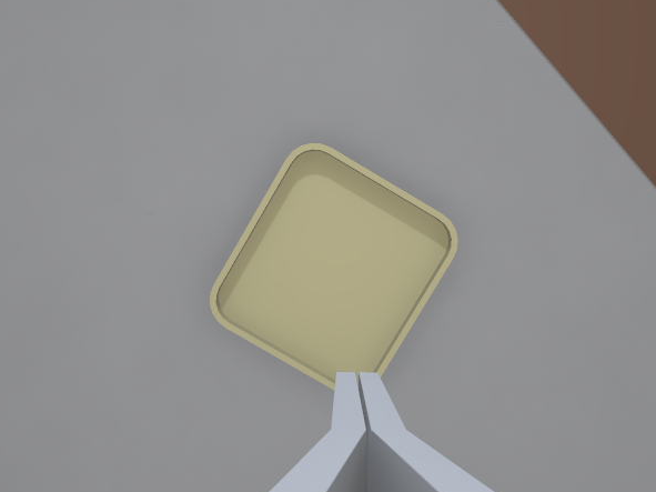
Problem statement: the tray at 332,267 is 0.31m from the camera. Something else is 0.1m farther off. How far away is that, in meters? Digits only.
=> 0.41
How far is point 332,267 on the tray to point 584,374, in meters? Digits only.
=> 0.156
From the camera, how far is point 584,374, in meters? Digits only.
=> 0.318
